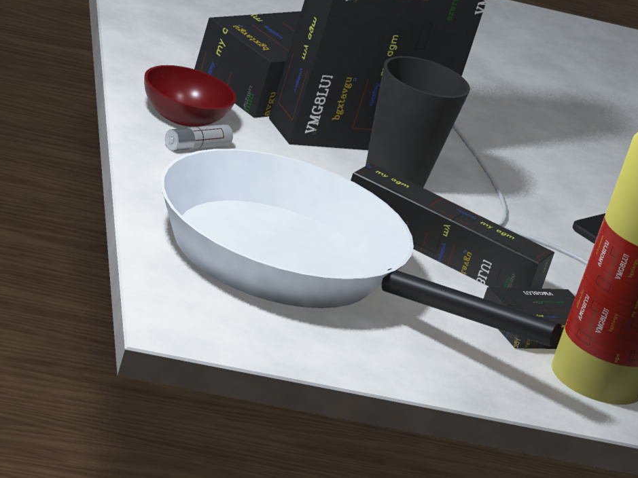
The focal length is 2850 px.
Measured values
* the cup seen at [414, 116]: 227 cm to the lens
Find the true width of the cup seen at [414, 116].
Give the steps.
Depth = 227.0 cm (as stated)
Opposite edges: (376, 104), (449, 133)
Apparent span = √((449 - 376)² + (133 - 104)²) = 79 px
True span = depth · apparent span / focal length = 227.0 · 79 / 2850 = 6.3 cm
